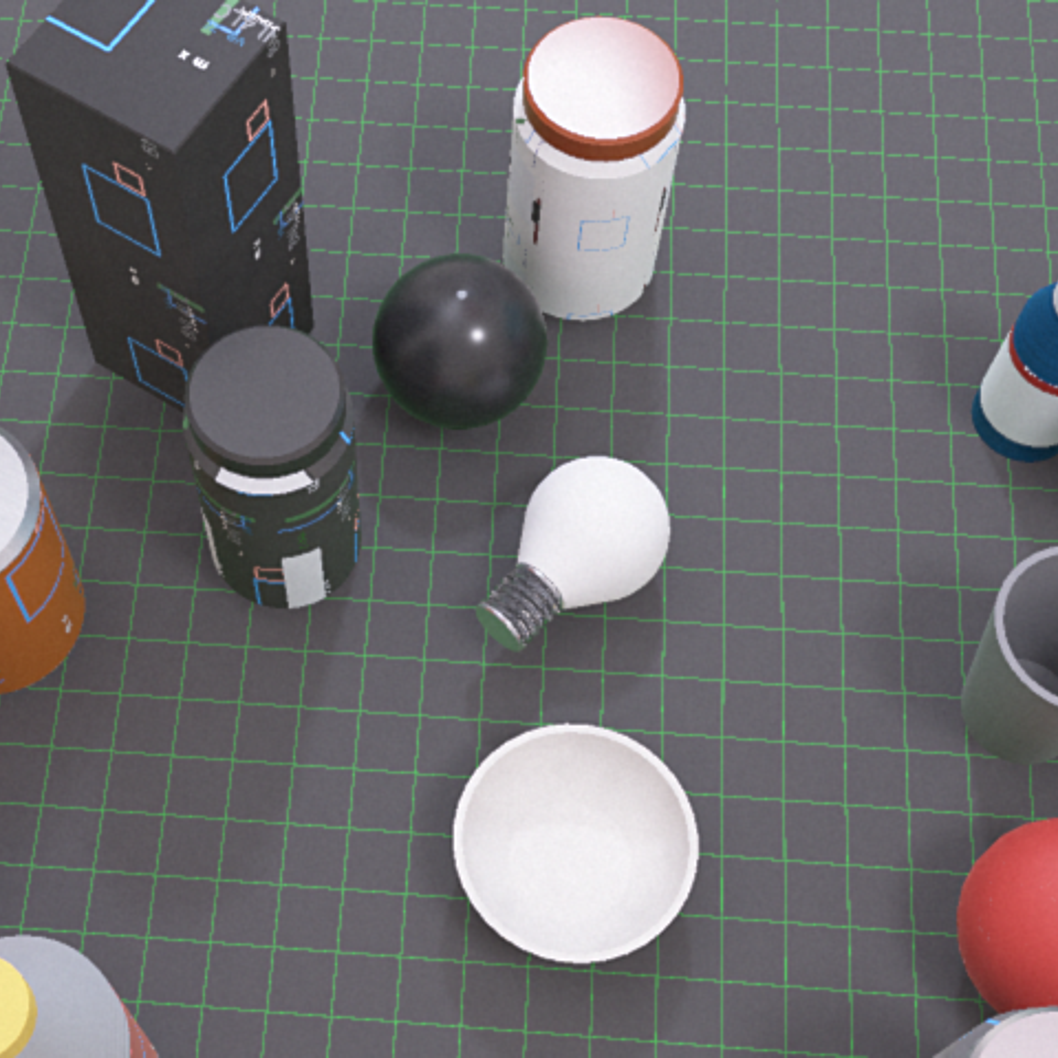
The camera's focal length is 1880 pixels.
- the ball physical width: 7.1 cm
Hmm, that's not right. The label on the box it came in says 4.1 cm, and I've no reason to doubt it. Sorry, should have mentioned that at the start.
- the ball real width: 4.1 cm
